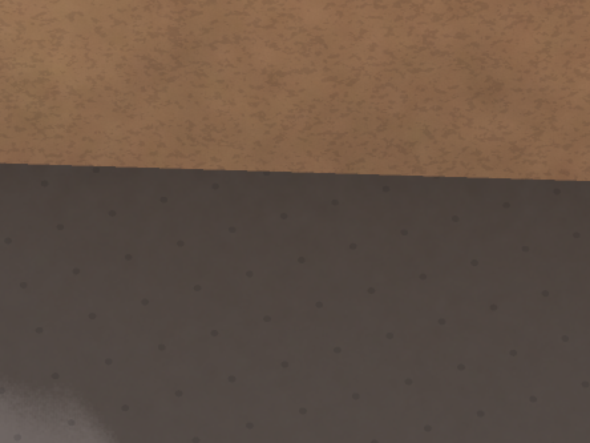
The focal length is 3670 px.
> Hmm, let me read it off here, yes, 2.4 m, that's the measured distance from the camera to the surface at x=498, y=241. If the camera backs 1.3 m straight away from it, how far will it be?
3.7 m
